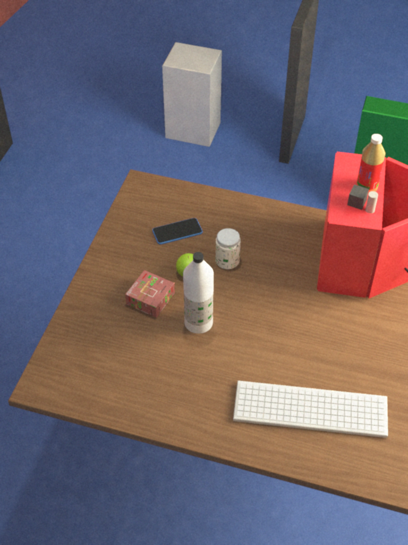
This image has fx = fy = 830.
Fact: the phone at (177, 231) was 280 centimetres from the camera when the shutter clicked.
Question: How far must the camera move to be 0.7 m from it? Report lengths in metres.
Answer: 2.1

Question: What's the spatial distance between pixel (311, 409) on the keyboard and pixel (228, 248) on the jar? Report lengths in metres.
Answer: 0.59

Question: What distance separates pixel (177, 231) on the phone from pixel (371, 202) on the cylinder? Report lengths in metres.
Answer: 0.71

